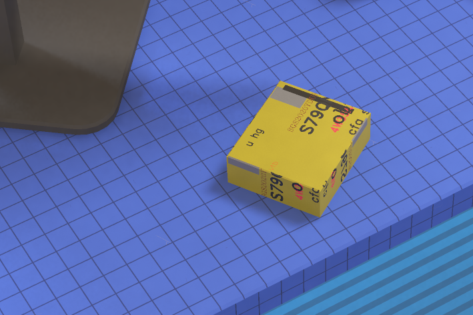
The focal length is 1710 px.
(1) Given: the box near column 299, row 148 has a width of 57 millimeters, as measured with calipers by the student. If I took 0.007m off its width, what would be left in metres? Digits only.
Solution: 0.05
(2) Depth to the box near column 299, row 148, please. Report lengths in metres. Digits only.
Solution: 0.865
